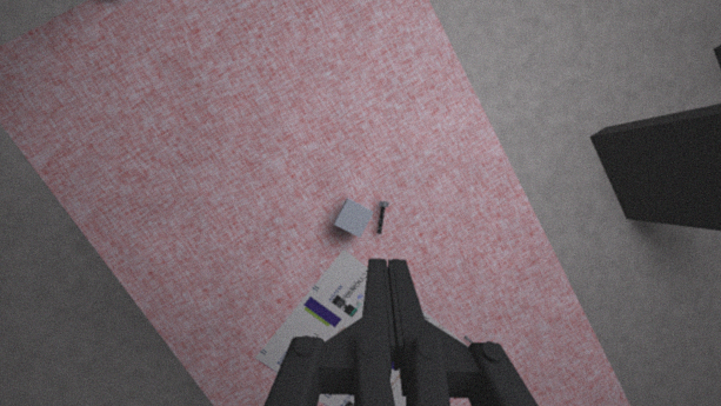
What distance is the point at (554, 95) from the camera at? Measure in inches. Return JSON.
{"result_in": 53.9}
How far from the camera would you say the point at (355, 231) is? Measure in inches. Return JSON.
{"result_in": 14.2}
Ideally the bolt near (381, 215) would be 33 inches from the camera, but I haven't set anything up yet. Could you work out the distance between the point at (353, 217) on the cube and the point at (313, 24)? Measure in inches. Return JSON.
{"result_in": 10.7}
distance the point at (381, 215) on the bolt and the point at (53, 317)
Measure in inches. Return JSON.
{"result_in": 67.7}
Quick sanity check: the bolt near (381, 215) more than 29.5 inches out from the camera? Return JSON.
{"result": false}
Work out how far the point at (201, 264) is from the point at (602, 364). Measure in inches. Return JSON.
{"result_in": 26.9}
